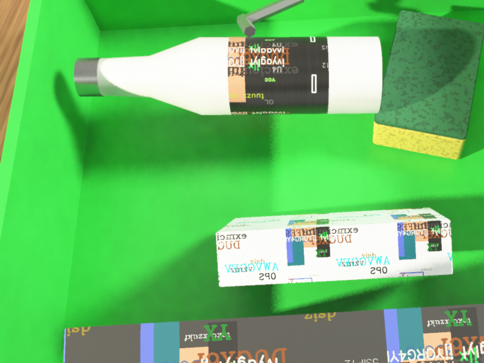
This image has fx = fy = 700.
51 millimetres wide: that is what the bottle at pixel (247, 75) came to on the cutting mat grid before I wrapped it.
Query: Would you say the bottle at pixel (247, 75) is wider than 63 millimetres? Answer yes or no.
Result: no
